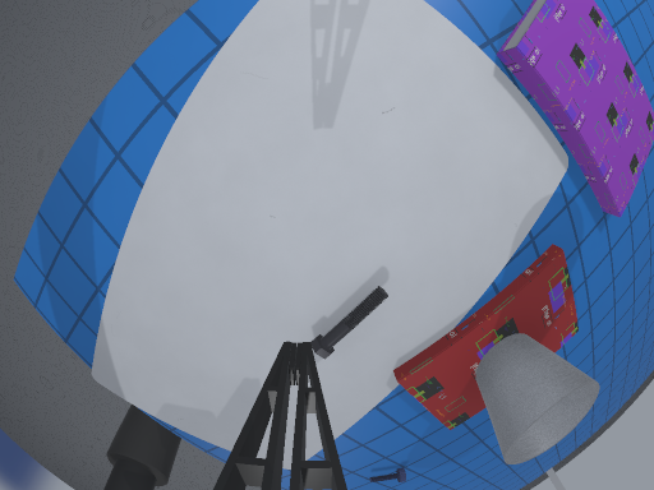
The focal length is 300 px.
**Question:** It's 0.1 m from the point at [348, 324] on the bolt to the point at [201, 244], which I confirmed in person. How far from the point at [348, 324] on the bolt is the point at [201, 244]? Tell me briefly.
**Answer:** I get 0.1 m.

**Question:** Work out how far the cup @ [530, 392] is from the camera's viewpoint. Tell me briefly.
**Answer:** The camera is 0.13 m from the cup @ [530, 392].

